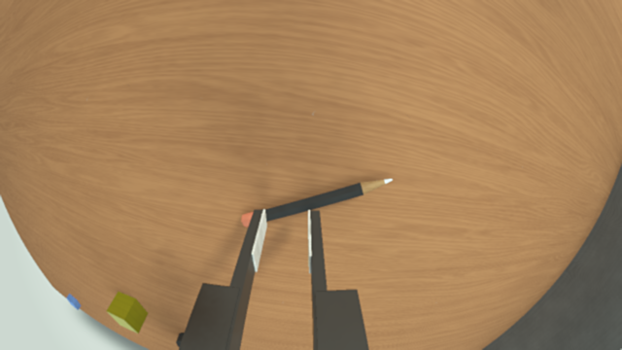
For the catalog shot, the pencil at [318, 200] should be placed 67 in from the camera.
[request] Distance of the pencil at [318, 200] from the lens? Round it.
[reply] 5 in
